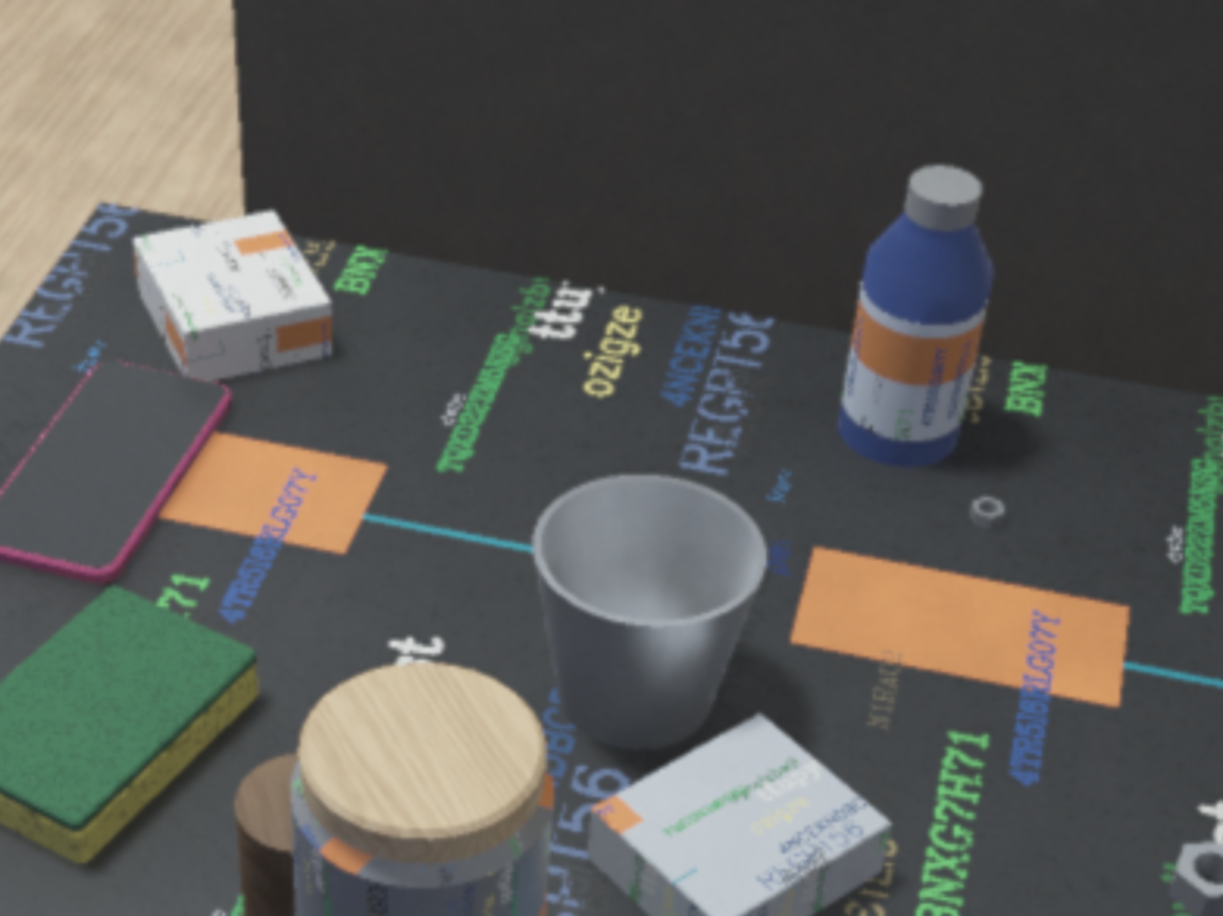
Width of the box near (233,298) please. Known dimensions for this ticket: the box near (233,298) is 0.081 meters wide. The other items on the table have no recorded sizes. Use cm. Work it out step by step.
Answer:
Actual span = 8.1 cm (your figure)
Answer: 8.1 cm
